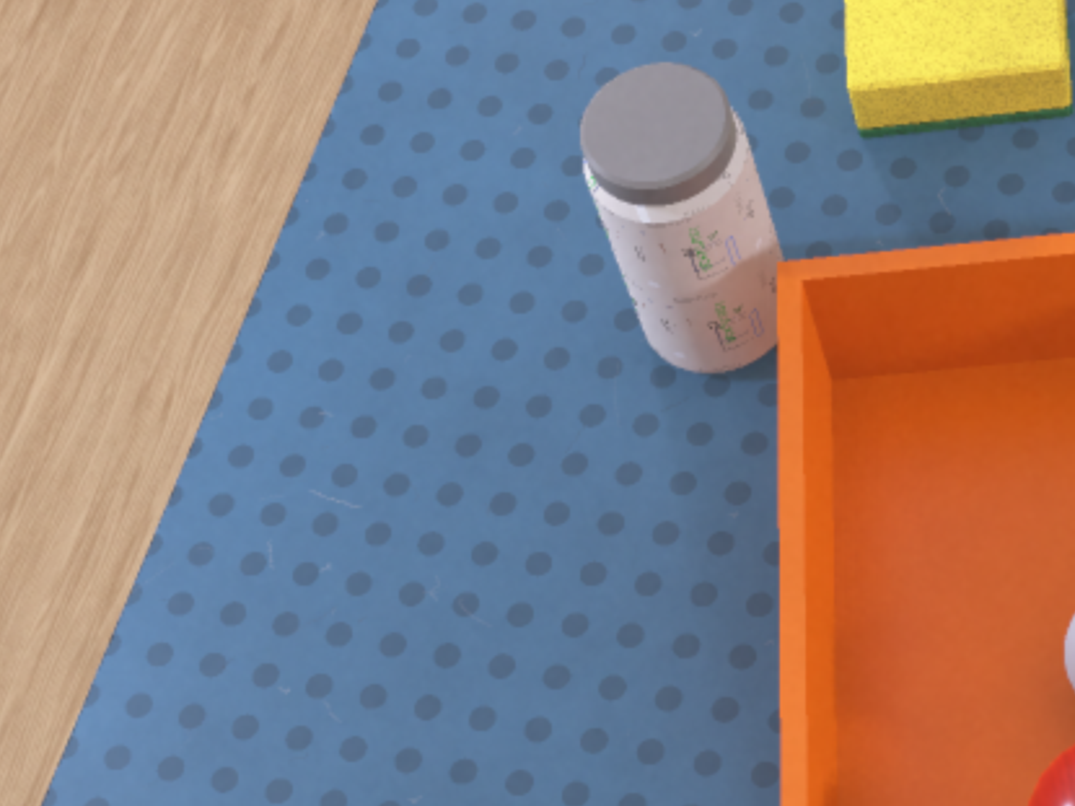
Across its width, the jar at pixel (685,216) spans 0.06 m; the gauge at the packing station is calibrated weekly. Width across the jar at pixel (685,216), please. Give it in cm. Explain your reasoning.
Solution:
Real size ≈ 6.0 cm (your figure)
There's nothing to calculate: the width is 6.0 cm.
